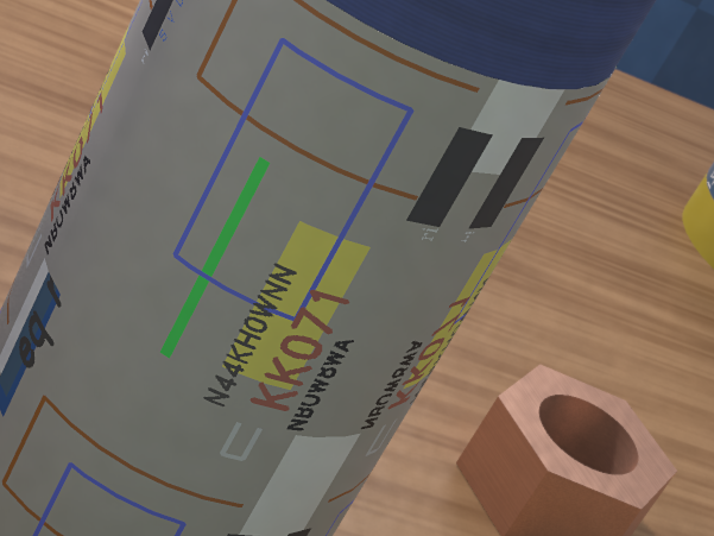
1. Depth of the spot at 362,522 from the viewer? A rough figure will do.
14 in.
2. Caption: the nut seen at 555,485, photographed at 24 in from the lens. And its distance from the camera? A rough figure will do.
24 in.
